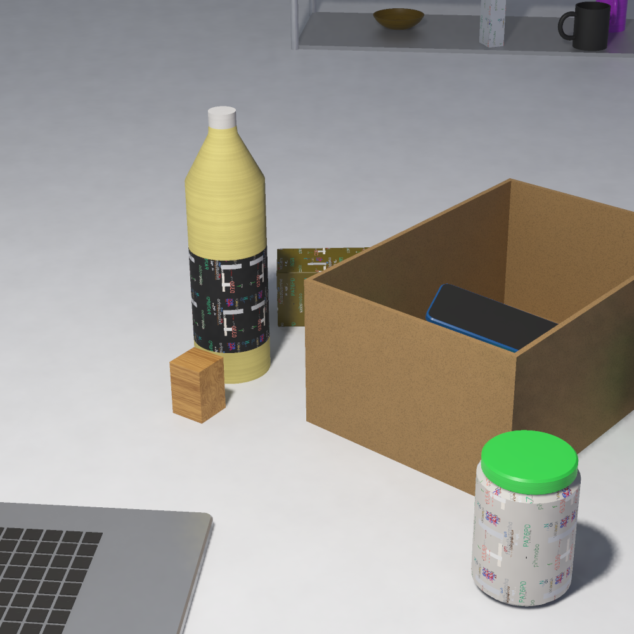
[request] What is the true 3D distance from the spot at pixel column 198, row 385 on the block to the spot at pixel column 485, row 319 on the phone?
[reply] 319 millimetres.
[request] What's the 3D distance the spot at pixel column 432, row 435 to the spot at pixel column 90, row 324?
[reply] 529 millimetres.
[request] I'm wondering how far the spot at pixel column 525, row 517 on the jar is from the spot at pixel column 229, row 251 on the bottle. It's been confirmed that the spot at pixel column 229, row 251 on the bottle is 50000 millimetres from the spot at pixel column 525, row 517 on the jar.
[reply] That 50000 millimetres doesn't fit this picture. I'd estimate 490 millimetres.
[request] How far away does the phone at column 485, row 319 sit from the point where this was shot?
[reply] 1446 millimetres.
